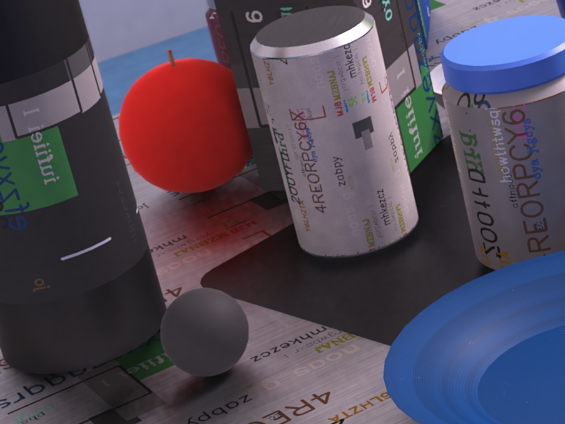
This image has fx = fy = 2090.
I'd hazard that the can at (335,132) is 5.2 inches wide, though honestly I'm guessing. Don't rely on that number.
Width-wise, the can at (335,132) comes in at 2.6 inches.
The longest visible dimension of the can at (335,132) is 5.3 inches.
